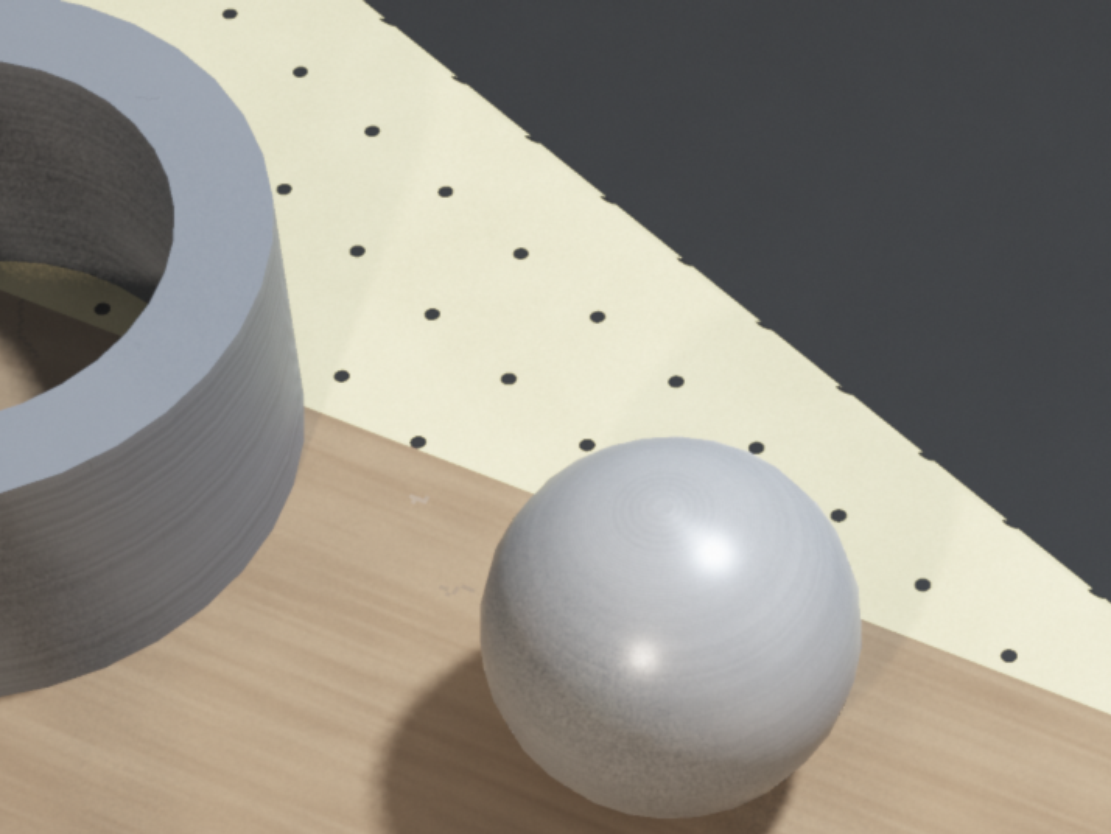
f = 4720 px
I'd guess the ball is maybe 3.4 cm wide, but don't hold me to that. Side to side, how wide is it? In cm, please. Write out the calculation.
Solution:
Distance from the camera ≈ 68.9 cm
Edge pixels: (536, 492), (805, 762)
Apparent span = √((805 − 536)² + (762 − 492)²) = 381 px
Actual span = distance from the camera × apparent span / focal length = 68.9 × 381 / 4720 = 5.6 cm
